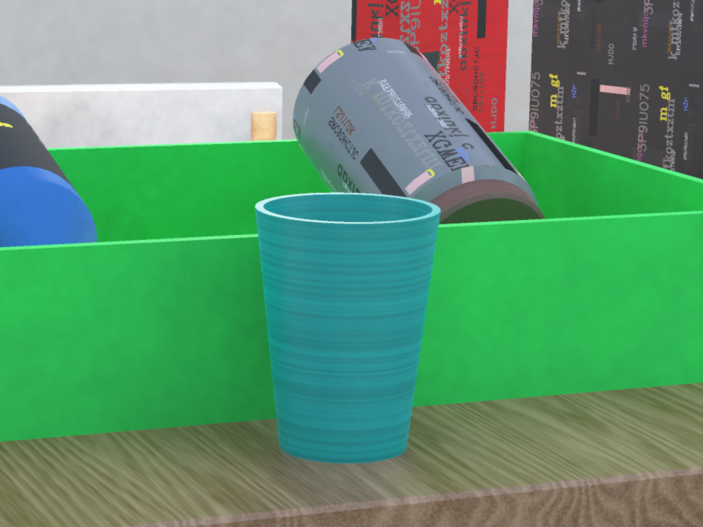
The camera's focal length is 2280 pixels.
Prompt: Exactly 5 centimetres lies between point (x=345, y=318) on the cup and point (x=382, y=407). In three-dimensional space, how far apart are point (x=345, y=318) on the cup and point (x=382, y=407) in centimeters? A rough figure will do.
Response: 5 centimetres

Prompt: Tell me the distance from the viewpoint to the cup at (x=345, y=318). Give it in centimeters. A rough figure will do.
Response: 108 centimetres

